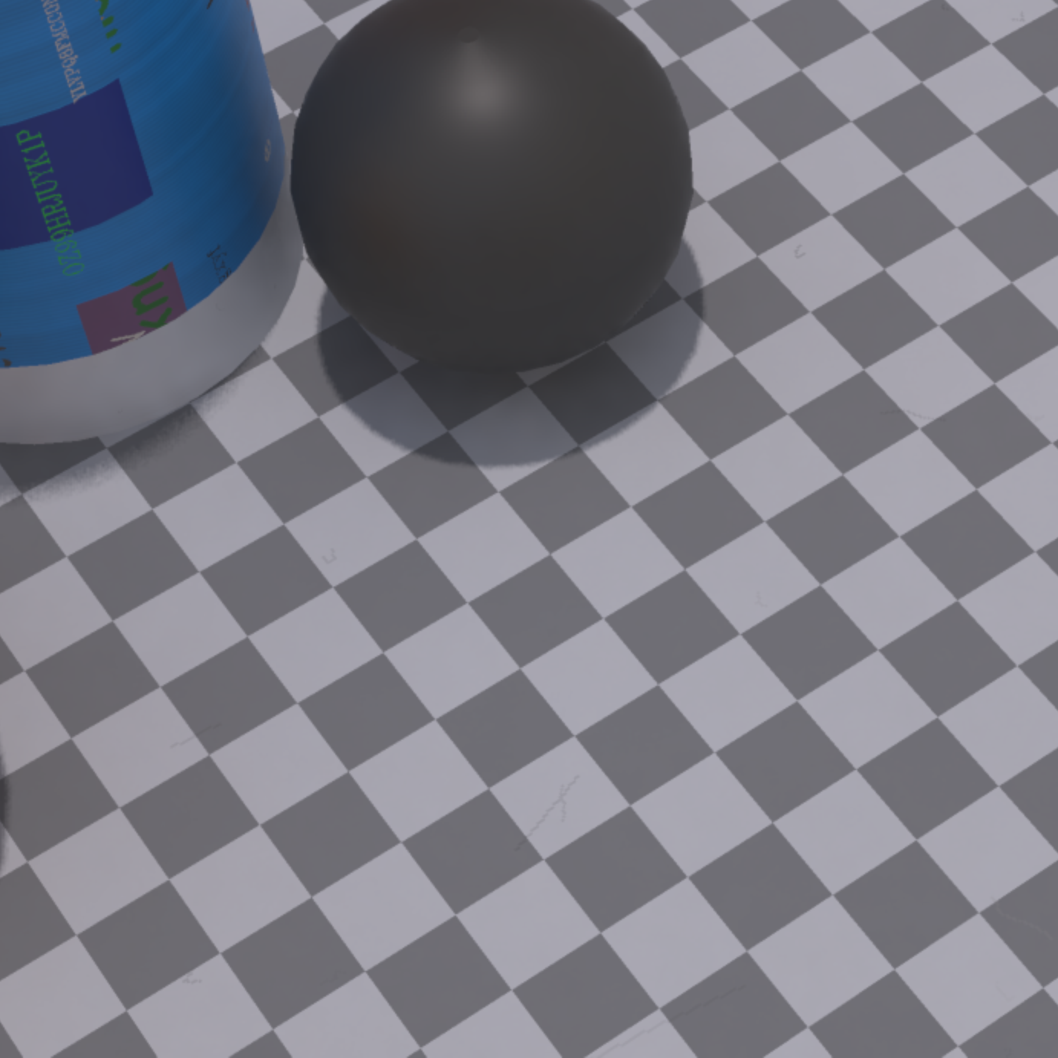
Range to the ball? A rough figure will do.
Roughly 38cm
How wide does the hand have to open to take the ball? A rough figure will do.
Roughly 5cm
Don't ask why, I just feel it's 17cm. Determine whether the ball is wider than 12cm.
Nope
